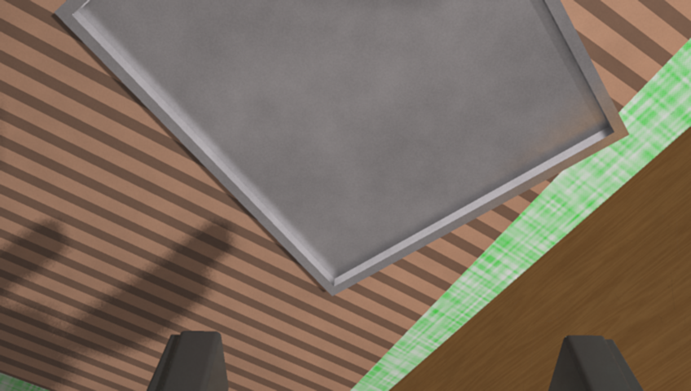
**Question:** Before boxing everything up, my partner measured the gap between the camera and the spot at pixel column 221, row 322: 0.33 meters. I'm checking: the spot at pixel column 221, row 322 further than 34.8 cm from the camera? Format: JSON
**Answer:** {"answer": false}

